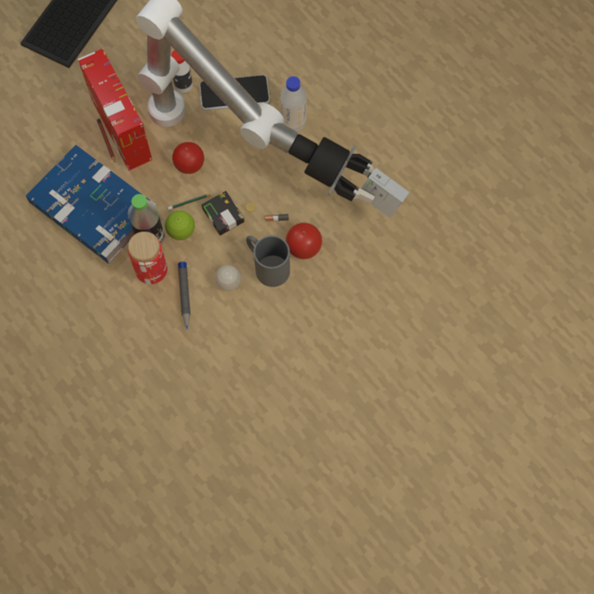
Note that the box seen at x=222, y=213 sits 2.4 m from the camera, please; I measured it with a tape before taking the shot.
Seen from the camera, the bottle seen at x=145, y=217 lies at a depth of 2.27 m.
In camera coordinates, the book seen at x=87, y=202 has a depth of 2.4 m.
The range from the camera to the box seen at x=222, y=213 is 2.4 m.
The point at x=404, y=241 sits 2.4 m from the camera.
